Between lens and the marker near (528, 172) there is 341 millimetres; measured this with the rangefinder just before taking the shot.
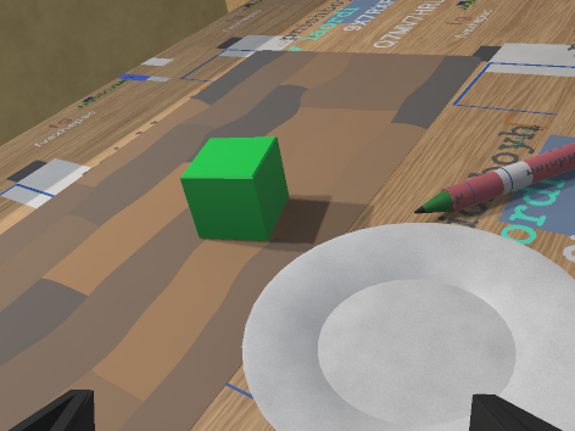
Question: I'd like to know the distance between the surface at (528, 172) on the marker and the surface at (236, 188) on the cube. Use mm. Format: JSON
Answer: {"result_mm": 167}

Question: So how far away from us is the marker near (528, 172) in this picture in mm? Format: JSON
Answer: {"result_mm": 341}

